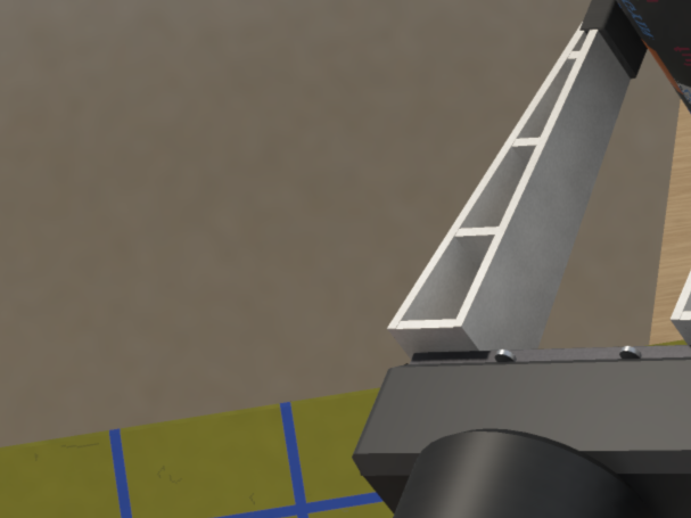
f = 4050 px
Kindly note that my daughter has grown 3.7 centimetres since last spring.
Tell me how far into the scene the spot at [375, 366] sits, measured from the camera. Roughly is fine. 190 centimetres
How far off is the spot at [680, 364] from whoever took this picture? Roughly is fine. 90 centimetres
